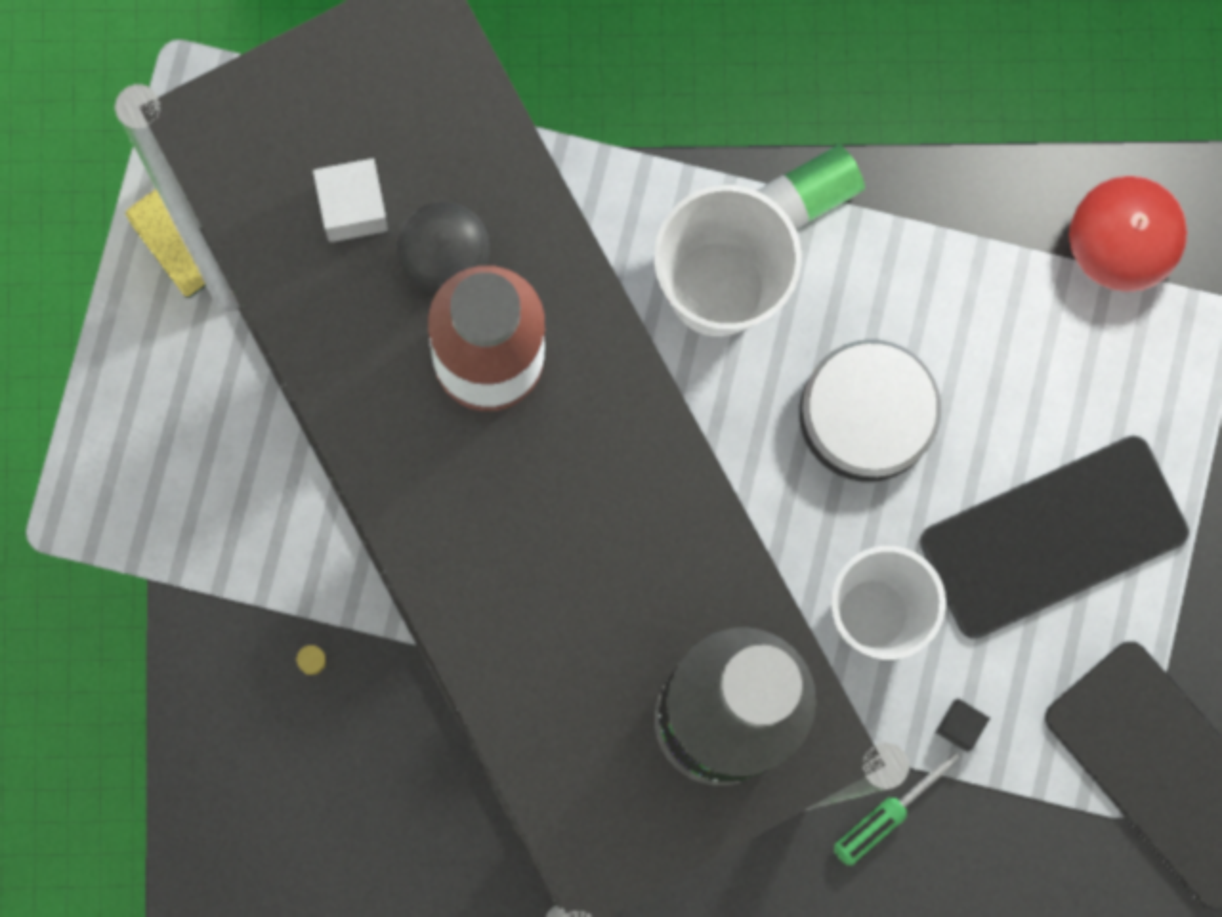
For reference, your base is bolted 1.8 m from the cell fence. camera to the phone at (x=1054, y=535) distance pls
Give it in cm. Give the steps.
Actual span ≈ 7.4 cm
Opposite edges: (1029, 482), (1079, 591)
Span in pixels = √((1079 − 1029)² + (591 − 482)²) = 120 px
Focal length ≈ 2850 px
Distance from the camera = focal length × actual span / span in pixels = 2850 × 7.4 / 120 = 175.8 cm
